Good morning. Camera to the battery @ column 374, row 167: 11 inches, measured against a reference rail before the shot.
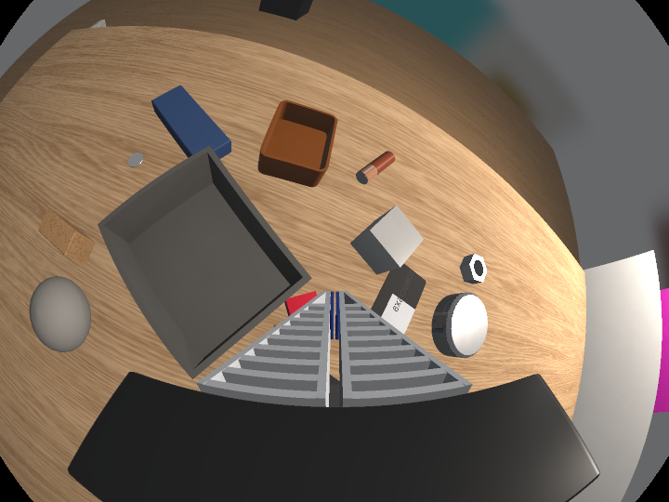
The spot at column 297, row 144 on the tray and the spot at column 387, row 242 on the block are 6.1 inches apart.
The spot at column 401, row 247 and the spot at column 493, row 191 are 12.9 inches apart.
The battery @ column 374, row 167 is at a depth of 11 inches.
